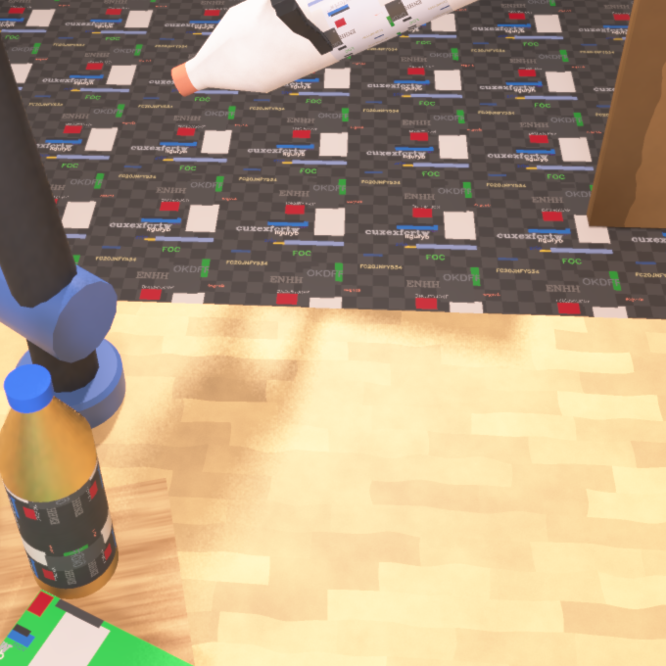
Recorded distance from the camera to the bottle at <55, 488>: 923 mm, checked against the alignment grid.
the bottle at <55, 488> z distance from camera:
923 mm
